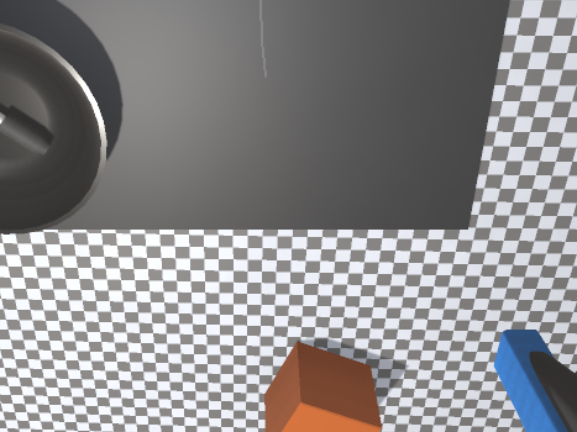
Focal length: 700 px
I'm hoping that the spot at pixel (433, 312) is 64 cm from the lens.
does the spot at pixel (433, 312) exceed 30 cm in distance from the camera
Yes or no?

yes

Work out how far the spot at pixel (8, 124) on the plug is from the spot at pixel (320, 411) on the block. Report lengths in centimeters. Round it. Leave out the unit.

25

